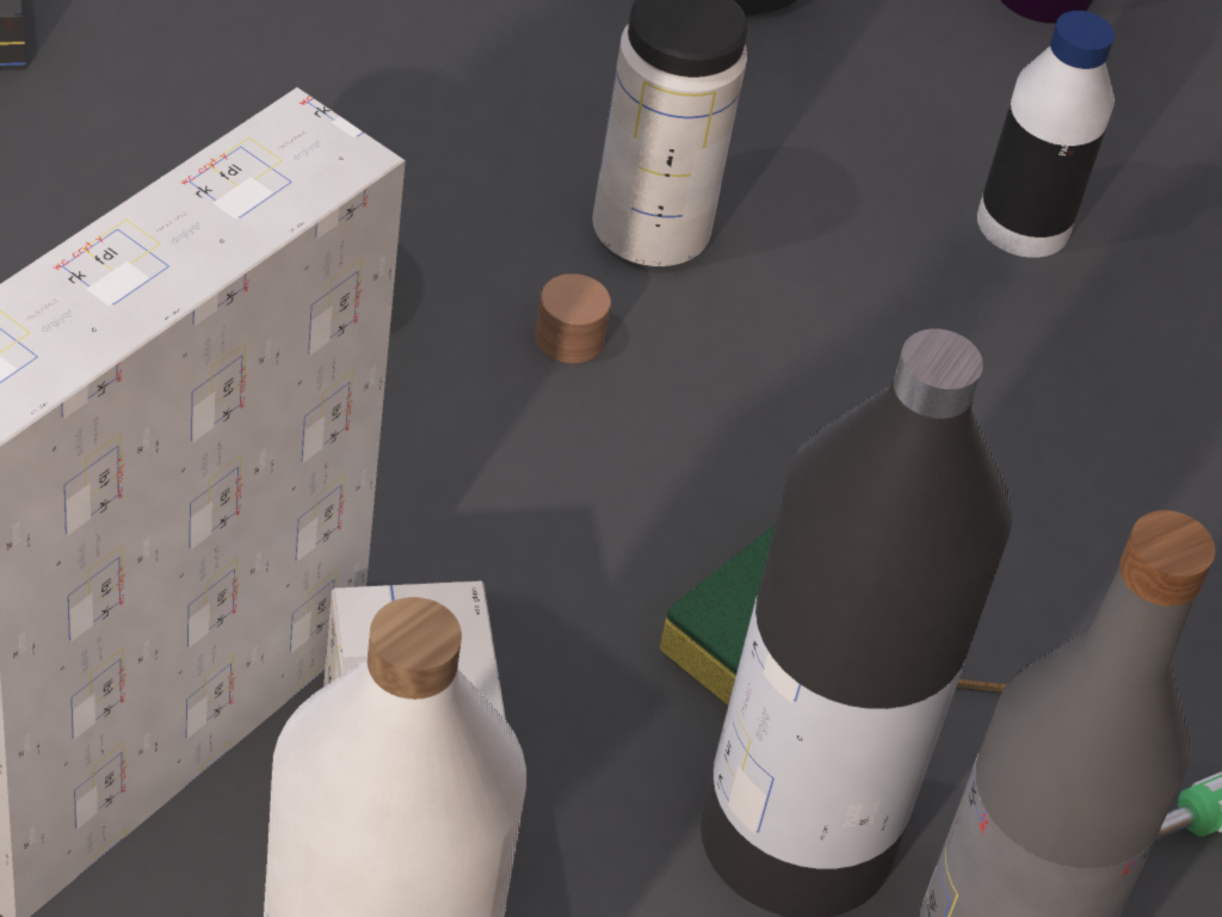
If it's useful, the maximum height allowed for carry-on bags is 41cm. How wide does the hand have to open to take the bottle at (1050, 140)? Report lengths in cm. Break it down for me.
Depth ≈ 149.3 cm
Endpoints: (1006, 118), (1098, 148)
Apparent span = sqrt((1098 - 1006)^2 + (148 - 118)^2) = 97 px
Focal length ≈ 2880 px
True span = depth * apparent span / focal length = 149.3 * 97 / 2880 = 5.0 cm
